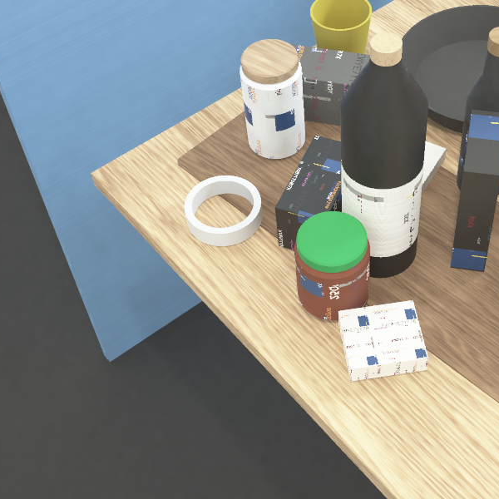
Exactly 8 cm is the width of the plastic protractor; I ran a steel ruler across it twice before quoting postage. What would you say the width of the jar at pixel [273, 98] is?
7.1 cm.
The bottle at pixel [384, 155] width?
8.4 cm.
